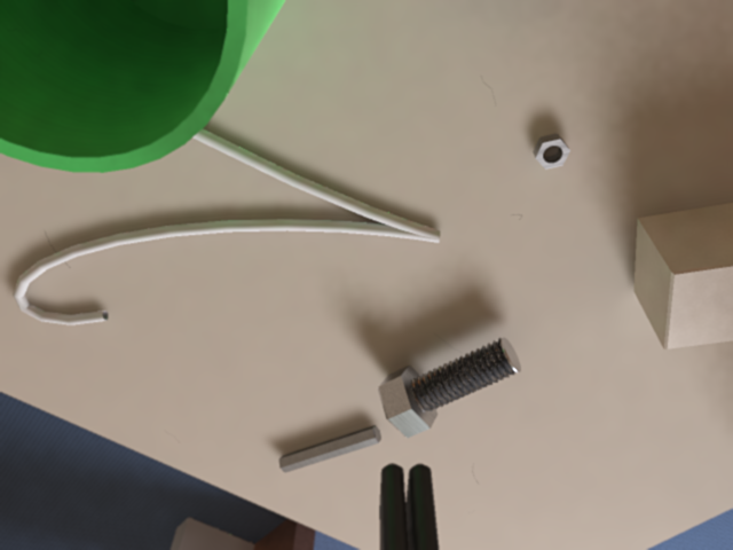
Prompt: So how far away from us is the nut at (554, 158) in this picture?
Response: I'd estimate 20 cm.

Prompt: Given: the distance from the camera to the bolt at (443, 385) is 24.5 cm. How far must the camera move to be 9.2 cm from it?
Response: That would be 15.3 cm.

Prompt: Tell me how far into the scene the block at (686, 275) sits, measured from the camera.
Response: Depth: 18.9 cm.

